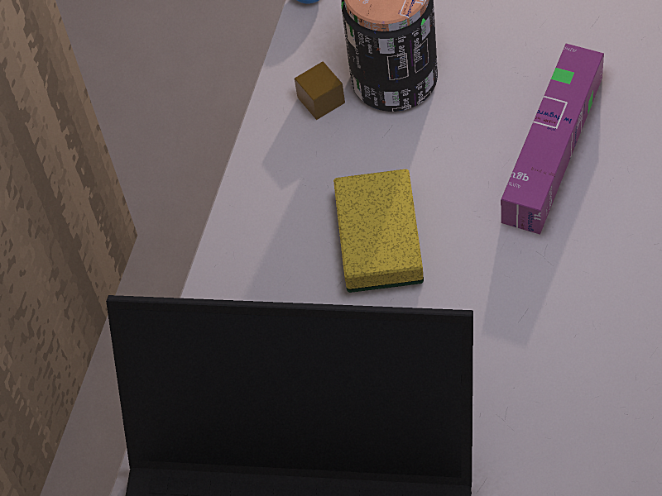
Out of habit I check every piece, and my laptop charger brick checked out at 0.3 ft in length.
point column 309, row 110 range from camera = 5.8 ft
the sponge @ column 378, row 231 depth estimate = 5.4 ft
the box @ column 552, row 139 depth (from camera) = 5.5 ft
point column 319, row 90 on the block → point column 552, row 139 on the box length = 0.8 ft
